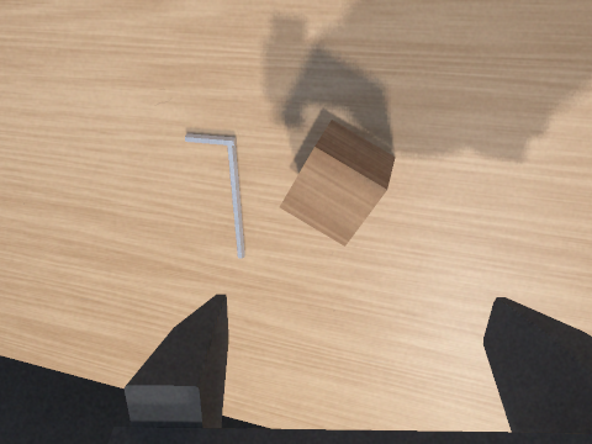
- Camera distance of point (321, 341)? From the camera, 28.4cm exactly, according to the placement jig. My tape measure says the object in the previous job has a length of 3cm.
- 28.4cm
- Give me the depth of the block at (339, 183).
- 19.2cm
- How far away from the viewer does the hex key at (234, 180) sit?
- 23.9cm
